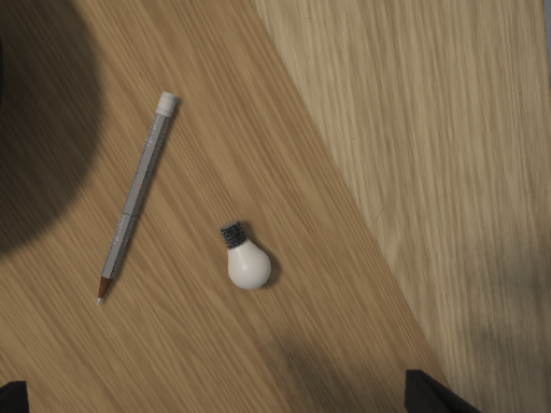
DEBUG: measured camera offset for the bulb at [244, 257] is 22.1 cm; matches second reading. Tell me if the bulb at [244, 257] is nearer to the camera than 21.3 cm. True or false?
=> false
